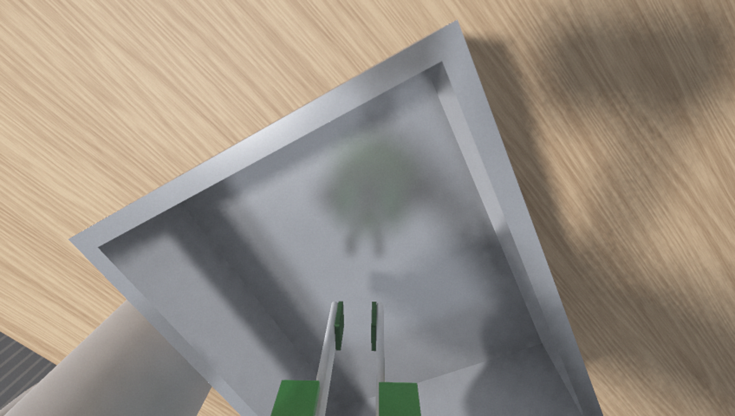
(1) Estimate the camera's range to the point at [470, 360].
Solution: Around 21.9 centimetres.
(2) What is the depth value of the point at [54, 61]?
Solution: The camera is 15.7 centimetres from the point at [54, 61].
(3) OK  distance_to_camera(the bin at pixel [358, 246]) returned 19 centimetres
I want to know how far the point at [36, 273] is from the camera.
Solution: It's 21.2 centimetres away.
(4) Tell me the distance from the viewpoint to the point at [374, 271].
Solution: It's 19.6 centimetres away.
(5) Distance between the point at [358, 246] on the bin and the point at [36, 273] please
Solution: I get 20.4 centimetres.
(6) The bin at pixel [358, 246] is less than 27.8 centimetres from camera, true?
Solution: yes
